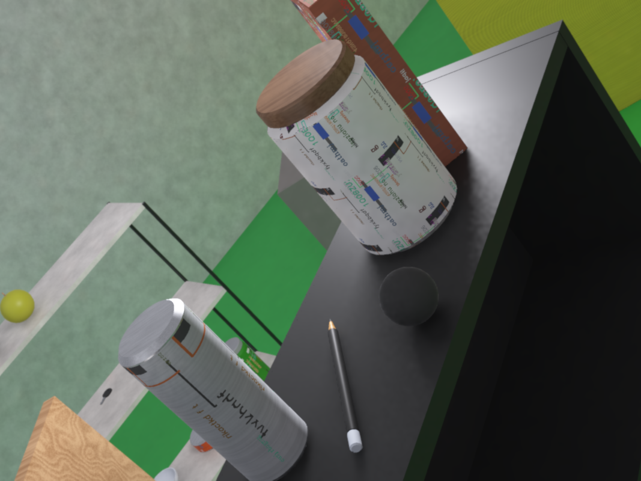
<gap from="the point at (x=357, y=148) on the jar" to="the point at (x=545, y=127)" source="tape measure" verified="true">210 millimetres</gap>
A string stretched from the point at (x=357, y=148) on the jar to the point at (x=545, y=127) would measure 210 millimetres.
